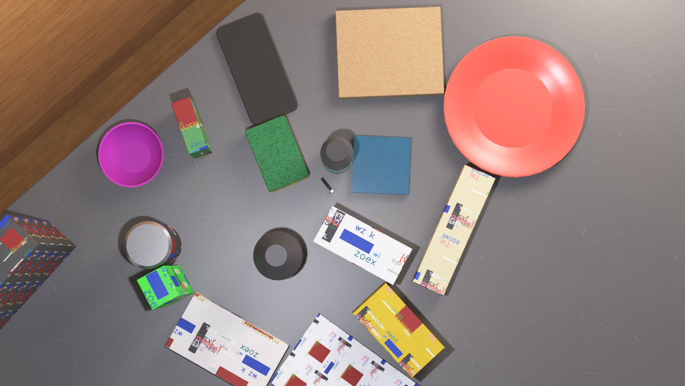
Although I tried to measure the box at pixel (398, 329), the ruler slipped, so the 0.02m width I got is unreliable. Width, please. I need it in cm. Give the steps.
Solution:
Depth ≈ 187.0 cm
Edge pixels: (381, 344), (414, 314)
Span in pixels = √((414 - 381)² + (344 - 314)²) = 45 px
Focal length ≈ 1340 px
Actual span = depth × span in pixels / focal length = 187.0 × 45 / 1340 = 6.3 cm
